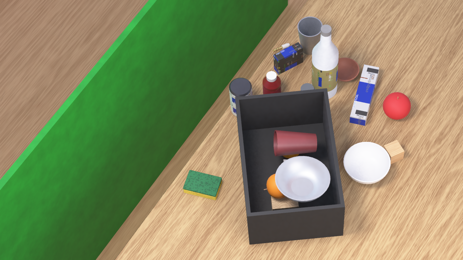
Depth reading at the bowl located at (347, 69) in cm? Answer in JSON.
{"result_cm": 351}

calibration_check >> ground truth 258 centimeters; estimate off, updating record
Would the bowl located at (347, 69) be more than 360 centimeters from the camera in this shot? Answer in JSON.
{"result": false}

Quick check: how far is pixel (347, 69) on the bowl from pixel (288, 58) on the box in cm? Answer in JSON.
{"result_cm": 14}

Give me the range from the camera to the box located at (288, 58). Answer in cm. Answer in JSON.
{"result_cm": 255}

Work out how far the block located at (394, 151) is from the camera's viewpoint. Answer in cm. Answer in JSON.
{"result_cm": 243}

